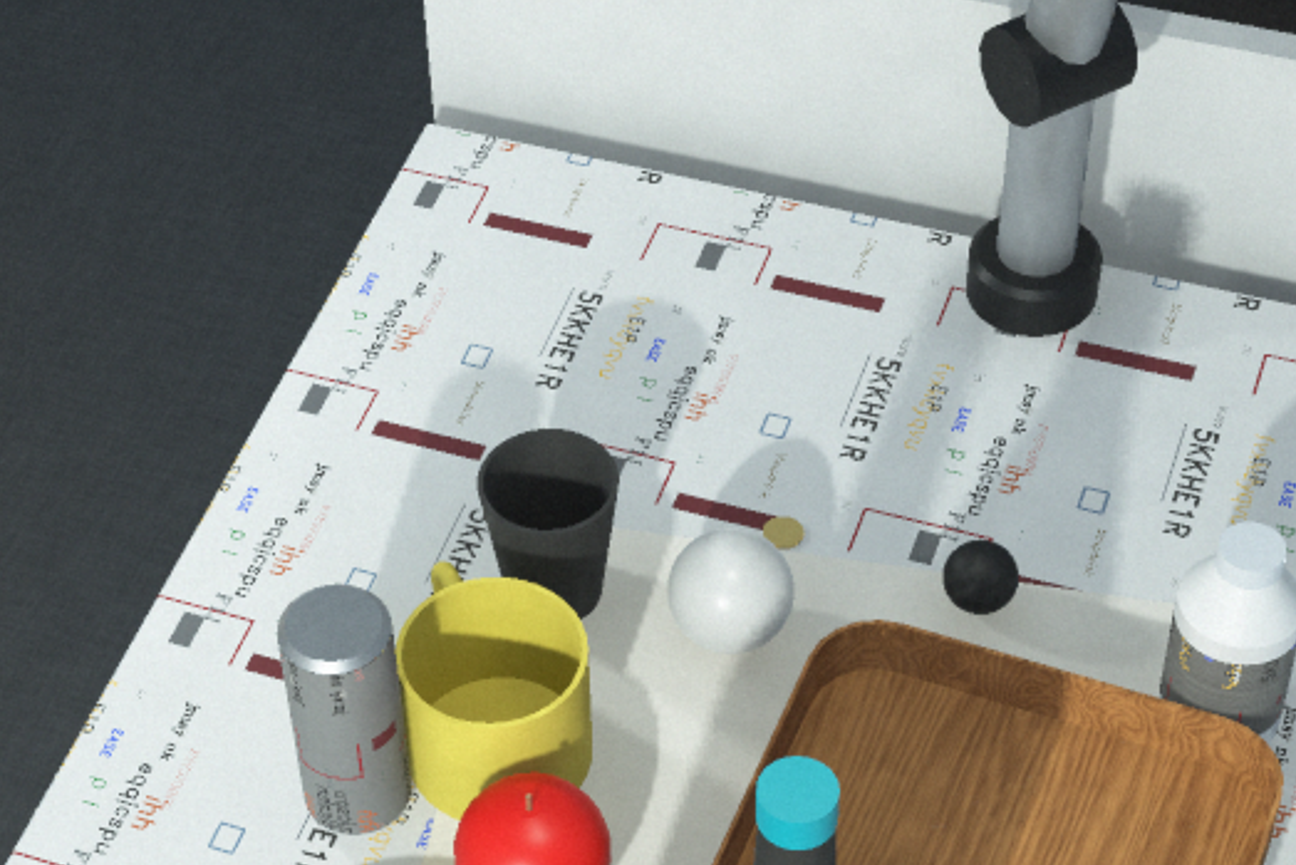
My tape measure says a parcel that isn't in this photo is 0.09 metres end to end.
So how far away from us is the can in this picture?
1.4 metres
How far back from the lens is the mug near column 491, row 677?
1.53 metres
